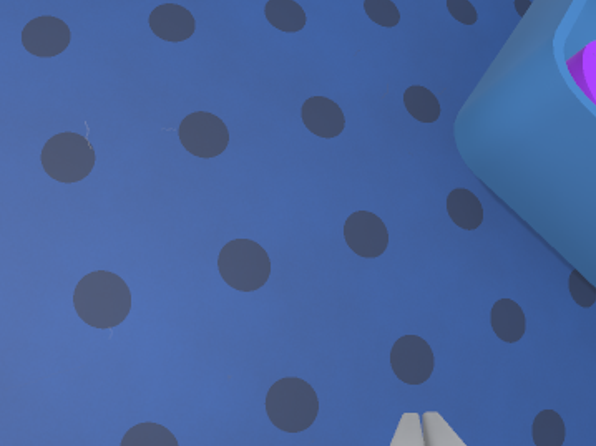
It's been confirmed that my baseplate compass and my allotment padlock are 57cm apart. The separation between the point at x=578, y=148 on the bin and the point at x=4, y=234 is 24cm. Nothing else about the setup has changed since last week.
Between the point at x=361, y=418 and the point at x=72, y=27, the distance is 20.6cm.
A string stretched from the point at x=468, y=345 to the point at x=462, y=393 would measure 2.3cm.
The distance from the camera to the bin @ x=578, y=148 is 26.6cm.
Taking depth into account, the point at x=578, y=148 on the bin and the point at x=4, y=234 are 24cm apart.
